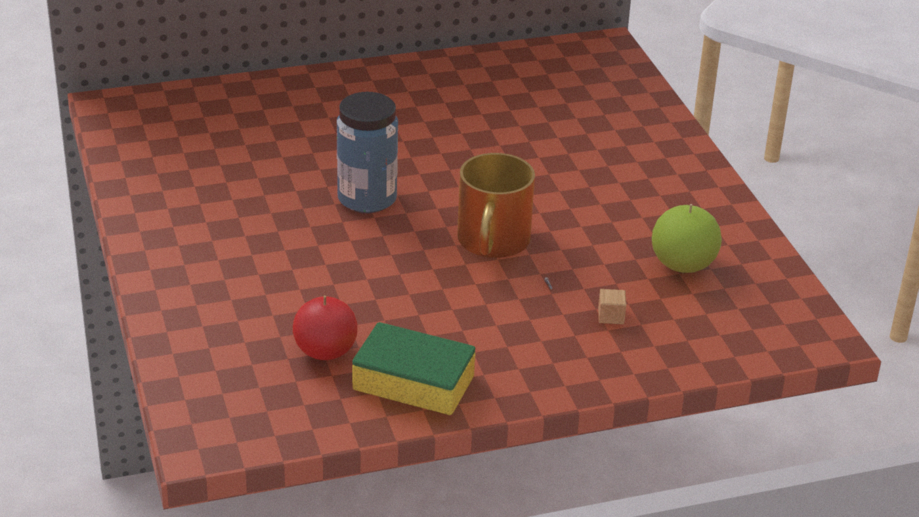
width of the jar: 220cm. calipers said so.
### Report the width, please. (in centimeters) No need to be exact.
About 6cm, going by the photo. Is 220cm a typo?

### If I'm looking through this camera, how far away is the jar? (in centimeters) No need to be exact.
That's 191cm.

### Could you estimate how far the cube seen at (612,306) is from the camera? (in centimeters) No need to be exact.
Roughly 180cm from the viewpoint.

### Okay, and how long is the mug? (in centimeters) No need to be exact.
About 11cm.

